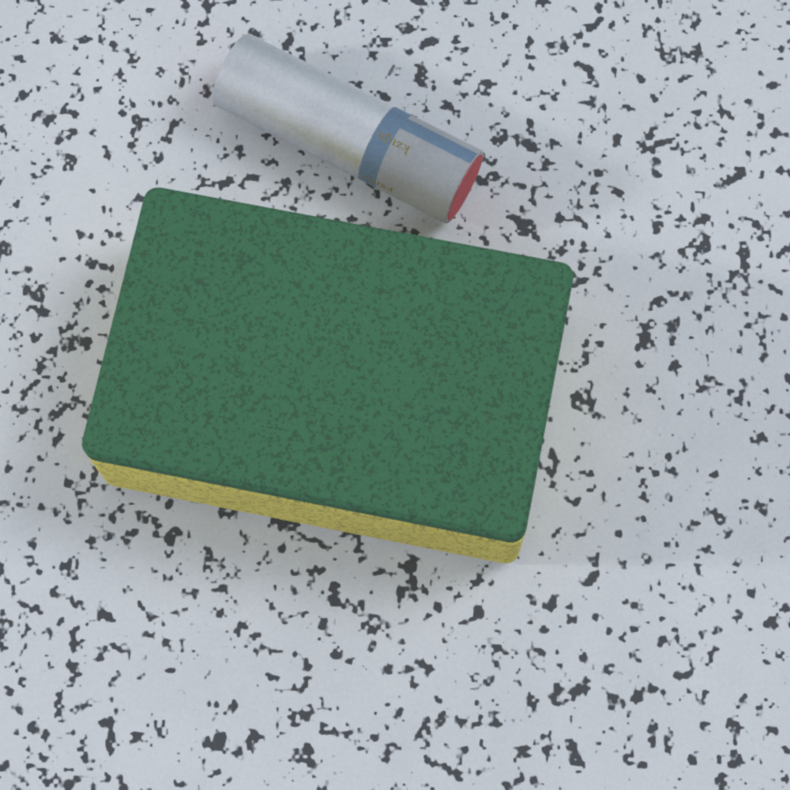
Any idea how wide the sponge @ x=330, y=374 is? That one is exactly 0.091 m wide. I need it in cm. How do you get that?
Real size ≈ 9.1 cm, as given
There's nothing to calculate: the width is 9.1 cm.
